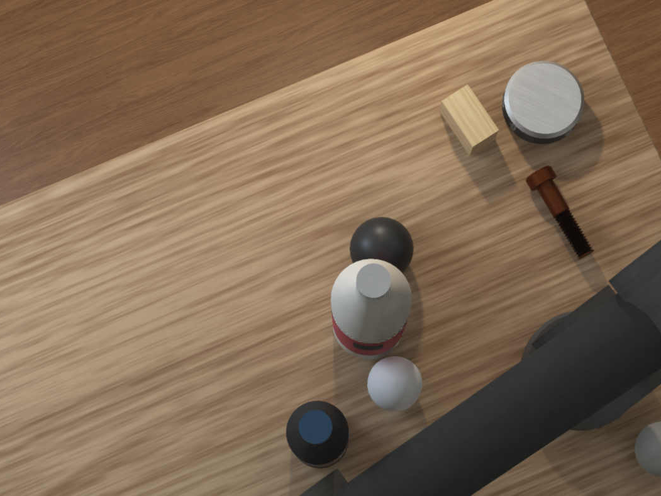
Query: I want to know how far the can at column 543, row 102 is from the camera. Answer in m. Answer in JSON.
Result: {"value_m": 1.62}
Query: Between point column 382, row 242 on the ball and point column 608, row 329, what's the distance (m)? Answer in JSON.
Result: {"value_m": 0.35}
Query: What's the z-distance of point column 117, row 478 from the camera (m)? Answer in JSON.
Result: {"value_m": 1.59}
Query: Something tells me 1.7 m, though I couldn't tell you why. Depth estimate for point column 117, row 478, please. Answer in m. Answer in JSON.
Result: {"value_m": 1.59}
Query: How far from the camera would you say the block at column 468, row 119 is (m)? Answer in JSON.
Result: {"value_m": 1.61}
